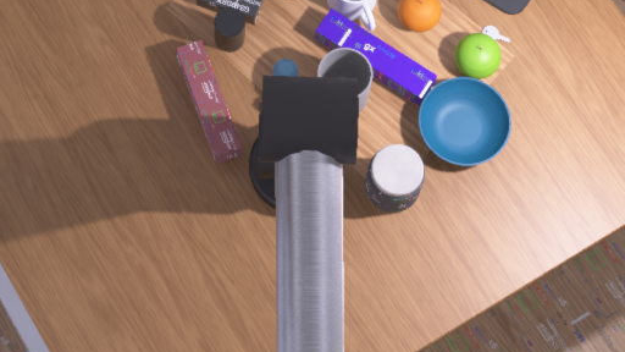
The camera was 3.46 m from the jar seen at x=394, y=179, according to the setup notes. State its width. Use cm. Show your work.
Depth: about 346.0 cm (as stated)
Edge pixels: (367, 169), (420, 187)
Span in pixels = sqrt((420 - 367)^2 + (187 - 169)^2) = 56 px
Focal length: about 1890 px
Physical span = depth * span in pixels / focal length = 346.0 * 56 / 1890 = 10.3 cm
